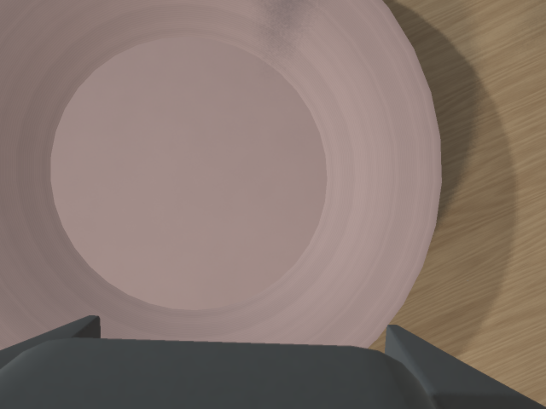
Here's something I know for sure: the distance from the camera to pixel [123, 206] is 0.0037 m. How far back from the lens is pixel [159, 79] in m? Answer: 0.183 m
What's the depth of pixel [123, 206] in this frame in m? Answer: I think there's been a mix-up: it looks like 0.19 m, not 0.0037 m.
